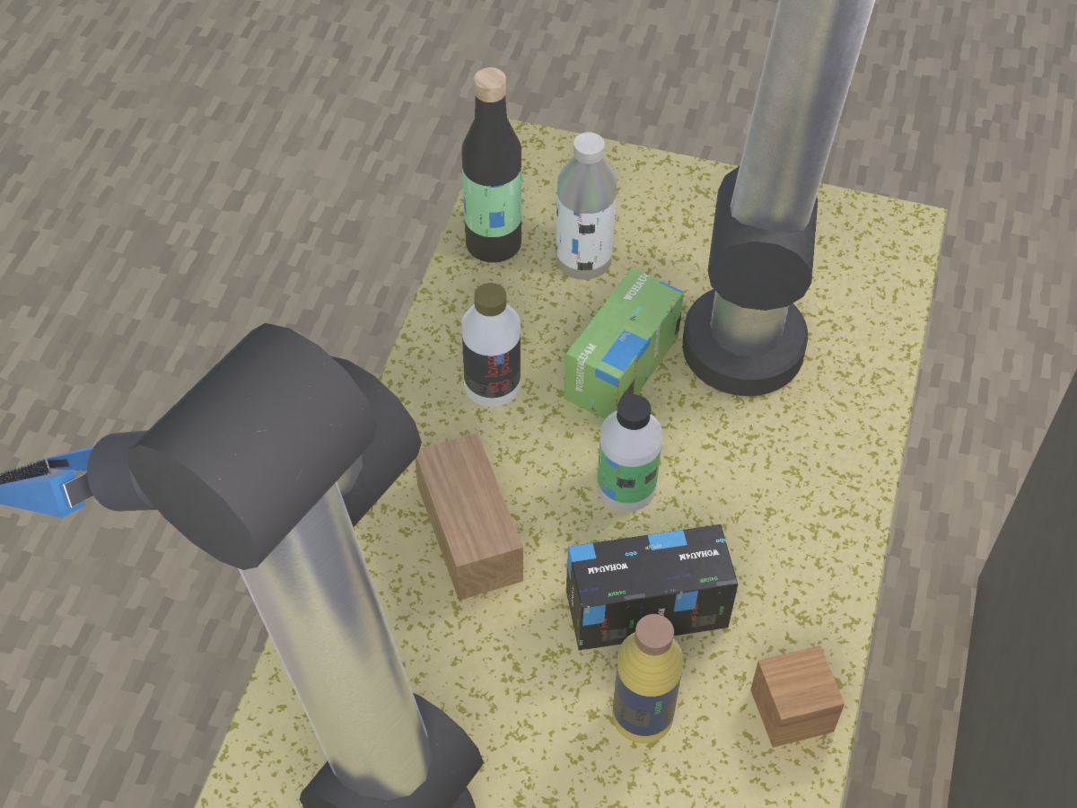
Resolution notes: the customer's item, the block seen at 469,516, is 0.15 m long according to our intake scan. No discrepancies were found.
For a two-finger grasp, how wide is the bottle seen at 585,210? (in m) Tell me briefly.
0.06 m

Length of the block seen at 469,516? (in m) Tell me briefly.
It's 0.15 m long.

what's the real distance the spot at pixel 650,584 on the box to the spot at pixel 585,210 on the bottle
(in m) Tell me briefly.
I get 0.43 m.

